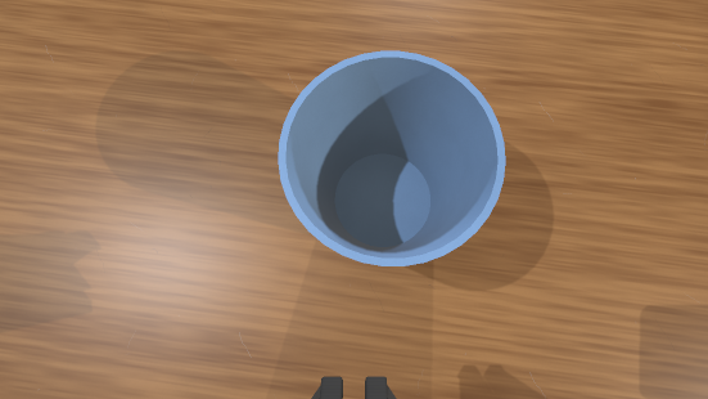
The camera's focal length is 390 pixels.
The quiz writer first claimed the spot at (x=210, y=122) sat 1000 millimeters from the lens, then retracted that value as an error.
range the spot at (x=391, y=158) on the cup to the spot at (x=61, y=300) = 204 millimeters.
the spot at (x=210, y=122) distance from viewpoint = 245 millimeters.
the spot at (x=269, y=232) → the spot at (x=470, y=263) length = 118 millimeters.
